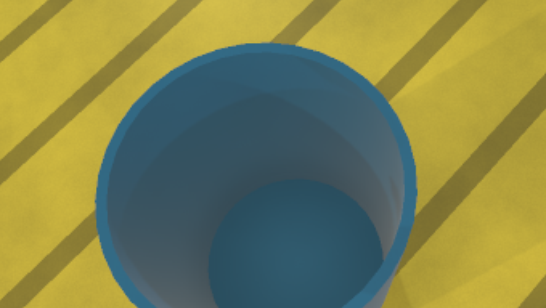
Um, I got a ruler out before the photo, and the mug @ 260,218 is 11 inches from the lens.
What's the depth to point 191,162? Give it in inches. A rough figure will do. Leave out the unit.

9

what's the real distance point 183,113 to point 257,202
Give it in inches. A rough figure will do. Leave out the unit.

4

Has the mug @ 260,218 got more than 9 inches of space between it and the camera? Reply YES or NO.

YES

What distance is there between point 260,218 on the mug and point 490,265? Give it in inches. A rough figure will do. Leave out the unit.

4

